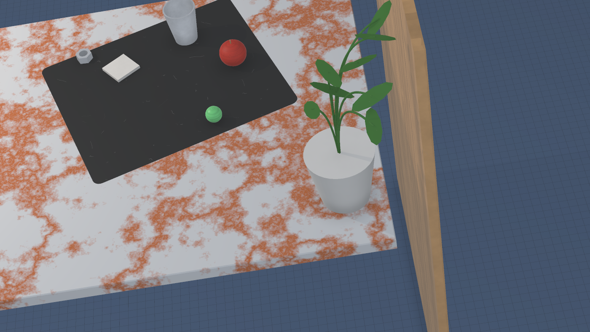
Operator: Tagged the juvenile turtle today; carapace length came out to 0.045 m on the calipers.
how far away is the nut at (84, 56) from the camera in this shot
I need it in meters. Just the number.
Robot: 2.9
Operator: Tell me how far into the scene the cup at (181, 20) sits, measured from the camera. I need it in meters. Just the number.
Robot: 2.8
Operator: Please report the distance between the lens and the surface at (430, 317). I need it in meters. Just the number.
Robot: 2.9
